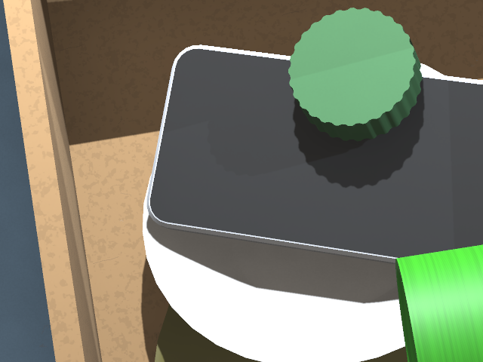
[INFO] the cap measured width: 0.05 m
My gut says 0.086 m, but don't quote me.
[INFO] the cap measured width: 0.05 m
